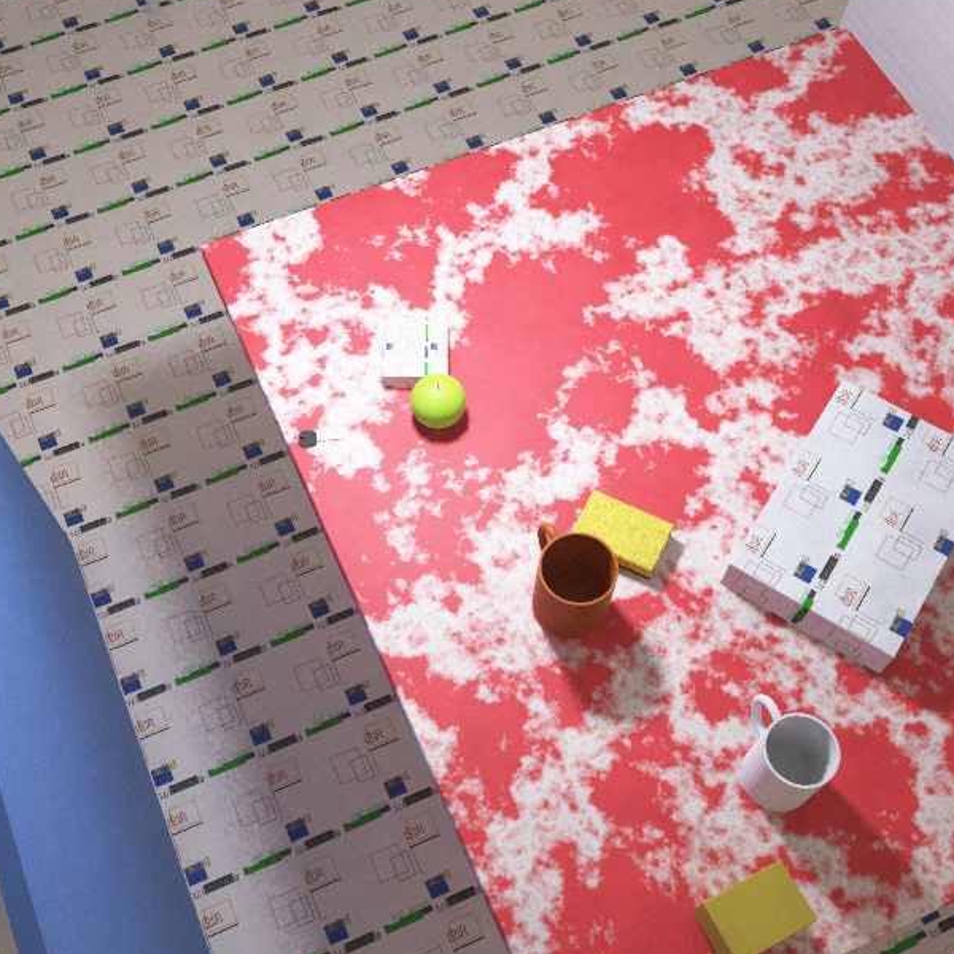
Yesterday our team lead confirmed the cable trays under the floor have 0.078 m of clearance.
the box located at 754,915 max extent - 0.1 m
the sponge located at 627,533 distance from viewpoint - 1.4 m
